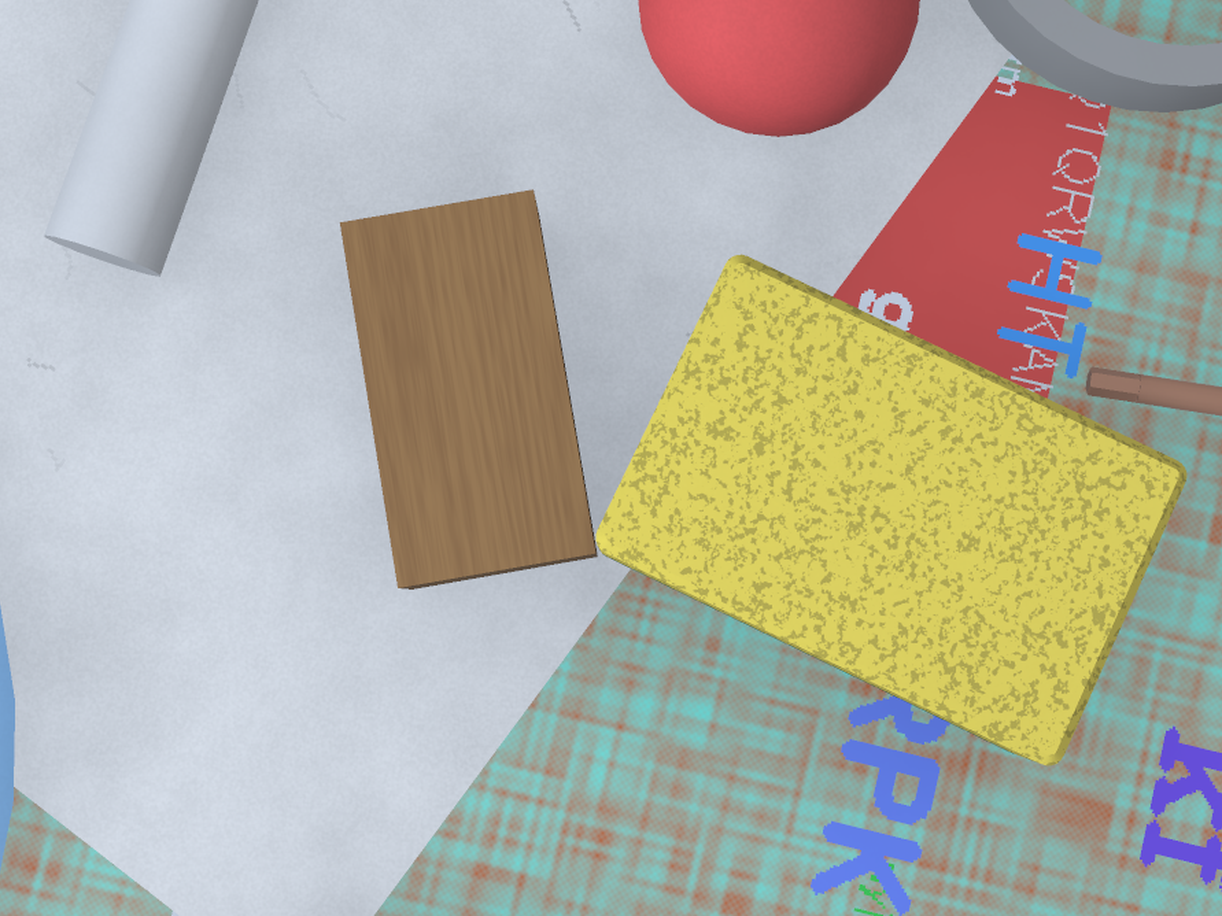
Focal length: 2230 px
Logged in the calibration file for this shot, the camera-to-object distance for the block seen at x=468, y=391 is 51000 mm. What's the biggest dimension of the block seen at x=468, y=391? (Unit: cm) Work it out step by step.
51000 mm can't be right, so I'll go by the picture.
Distance: about 43.7 cm
Endpoints: (435, 206), (498, 573)
Size in the image = sqrt((498 - 435)^2 + (573 - 206)^2) = 372 px
Actual size = distance * size in the image / focal length = 43.7 * 372 / 2230 = 7.3 cm
